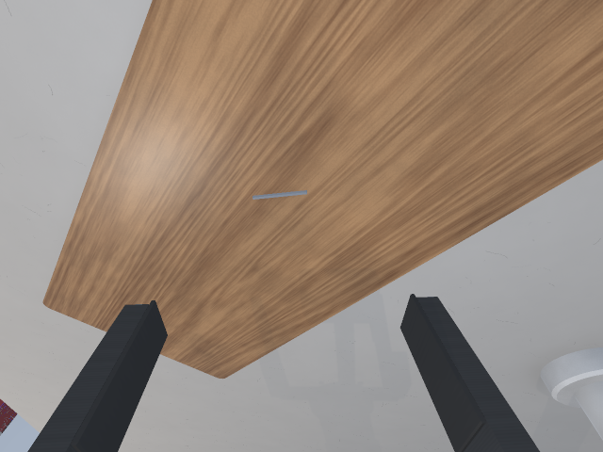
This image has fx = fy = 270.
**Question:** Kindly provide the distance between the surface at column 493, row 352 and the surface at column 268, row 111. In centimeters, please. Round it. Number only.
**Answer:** 33

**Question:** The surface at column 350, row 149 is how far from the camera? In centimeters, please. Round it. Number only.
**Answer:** 16

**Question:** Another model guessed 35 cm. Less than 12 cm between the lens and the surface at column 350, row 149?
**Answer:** no

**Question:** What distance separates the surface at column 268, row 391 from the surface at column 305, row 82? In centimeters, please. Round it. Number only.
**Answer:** 41

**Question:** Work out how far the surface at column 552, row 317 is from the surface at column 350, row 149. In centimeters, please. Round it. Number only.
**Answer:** 25

